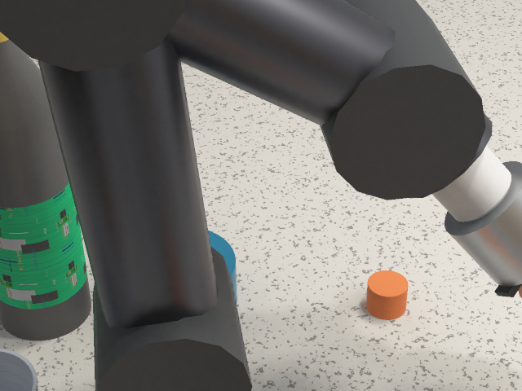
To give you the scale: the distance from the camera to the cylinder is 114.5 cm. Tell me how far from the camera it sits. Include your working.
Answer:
Distance = 114.5 cm (given)
Answer: 114.5 cm
